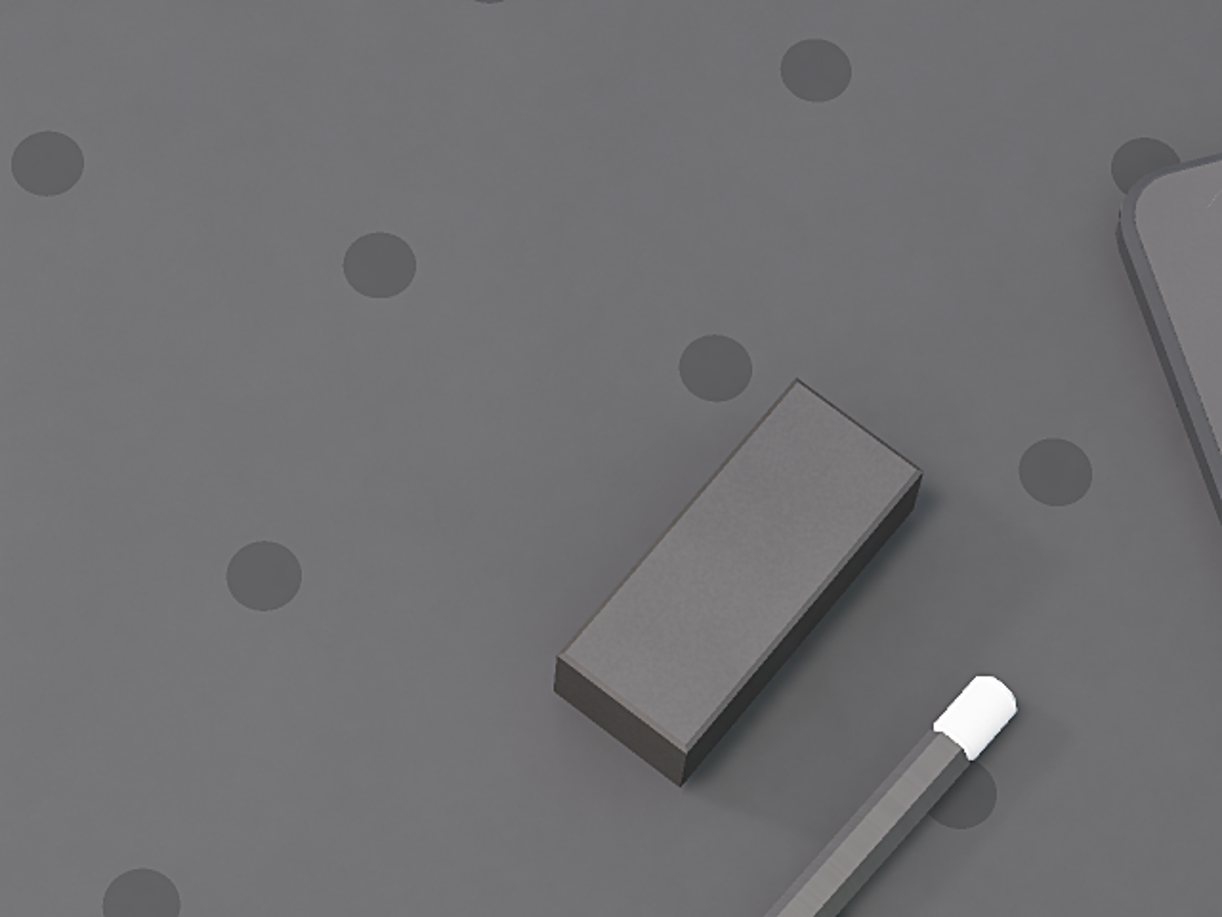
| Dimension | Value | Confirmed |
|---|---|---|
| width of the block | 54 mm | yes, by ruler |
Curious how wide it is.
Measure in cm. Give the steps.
True size ≈ 5.4 cm (your figure)
So the width is 5.4 cm.
